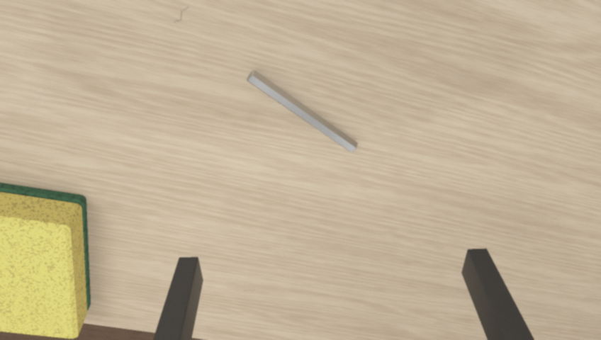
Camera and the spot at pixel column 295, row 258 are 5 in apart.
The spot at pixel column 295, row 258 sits 5 in from the camera.
